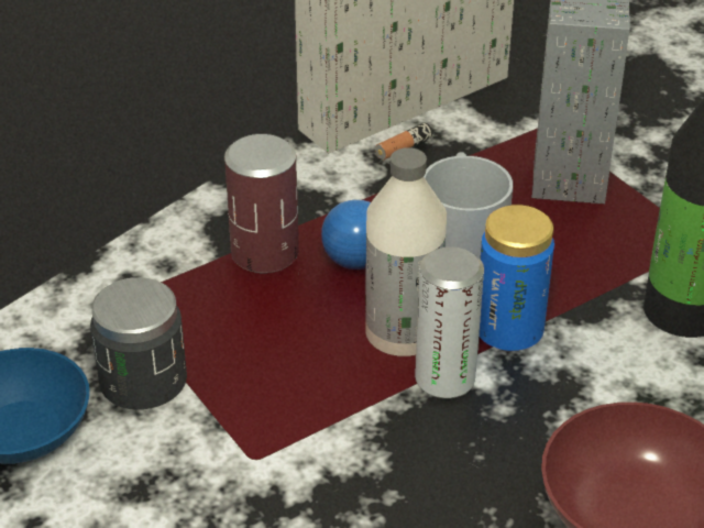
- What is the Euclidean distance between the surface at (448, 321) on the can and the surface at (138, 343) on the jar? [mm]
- Approximately 258 mm.
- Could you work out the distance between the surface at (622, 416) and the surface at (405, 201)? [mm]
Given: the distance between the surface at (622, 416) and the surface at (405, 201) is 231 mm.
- The stated value is 231 mm.
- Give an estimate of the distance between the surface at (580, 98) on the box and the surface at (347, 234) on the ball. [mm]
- I get 243 mm.
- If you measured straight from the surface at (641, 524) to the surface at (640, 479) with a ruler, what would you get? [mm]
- 44 mm
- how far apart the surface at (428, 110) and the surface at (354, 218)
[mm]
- It comes to 266 mm.
